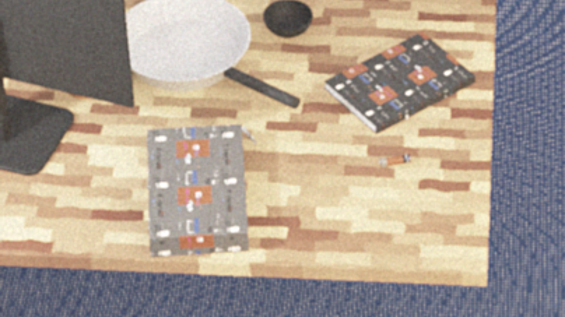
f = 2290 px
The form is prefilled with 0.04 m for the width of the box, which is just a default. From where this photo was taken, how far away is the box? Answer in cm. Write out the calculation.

Actual size: about 15.7 cm
Edge pixels: (149, 193), (245, 187)
Apparent size = sqrt((245 - 149)^2 + (193 - 187)^2) = 96 px
Distance from the camera = focal length * actual size / apparent size = 2290 * 15.7 / 96 = 374.5 cm
